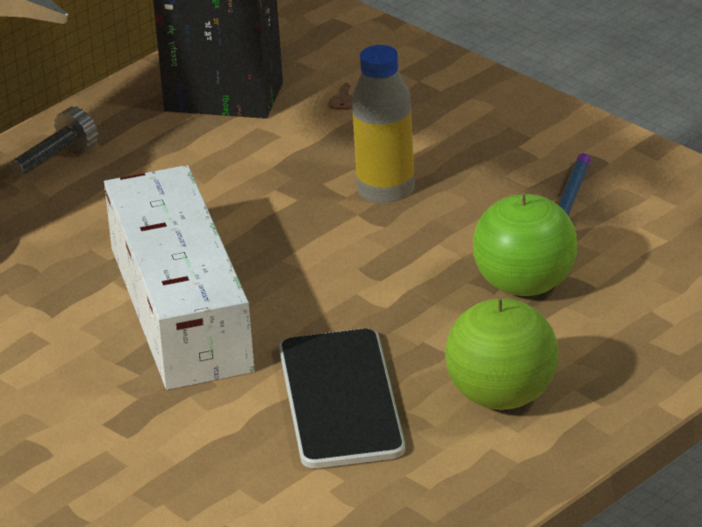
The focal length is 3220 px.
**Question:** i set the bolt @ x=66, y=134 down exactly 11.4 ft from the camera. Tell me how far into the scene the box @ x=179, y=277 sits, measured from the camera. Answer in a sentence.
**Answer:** The box @ x=179, y=277 sits 10.3 ft from the camera.

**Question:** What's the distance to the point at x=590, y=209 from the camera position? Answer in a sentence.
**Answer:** The point at x=590, y=209 sits 11 ft from the camera.

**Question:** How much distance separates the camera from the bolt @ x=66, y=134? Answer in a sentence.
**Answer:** The z-distance from the camera to the bolt @ x=66, y=134 is 11.4 ft.

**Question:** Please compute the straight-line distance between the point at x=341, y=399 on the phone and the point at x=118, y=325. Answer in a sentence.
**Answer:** The point at x=341, y=399 on the phone and the point at x=118, y=325 are 0.9 ft apart.

